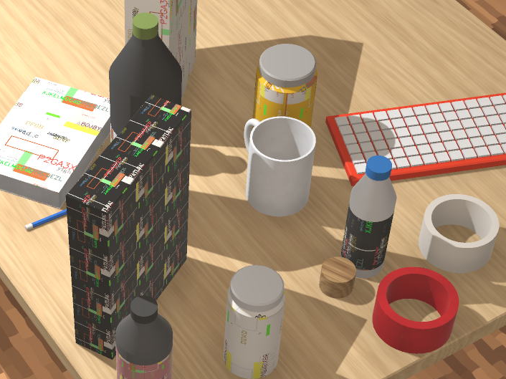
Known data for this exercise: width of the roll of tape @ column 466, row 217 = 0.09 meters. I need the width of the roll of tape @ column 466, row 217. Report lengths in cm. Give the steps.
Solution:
True span = 9.0 cm (your figure)
Answer: 9.0 cm
